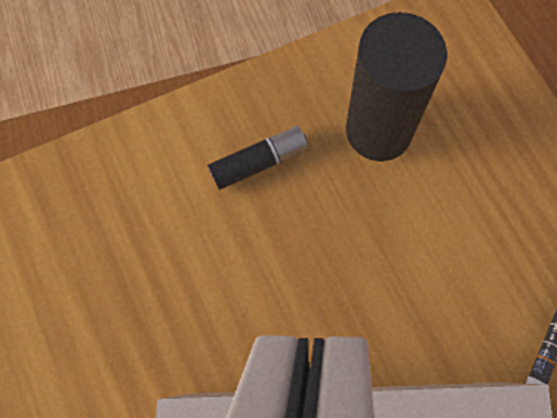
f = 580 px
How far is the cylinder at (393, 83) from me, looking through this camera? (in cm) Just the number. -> 22.7
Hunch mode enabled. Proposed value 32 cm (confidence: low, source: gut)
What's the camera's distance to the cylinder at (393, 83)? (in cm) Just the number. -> 22.7
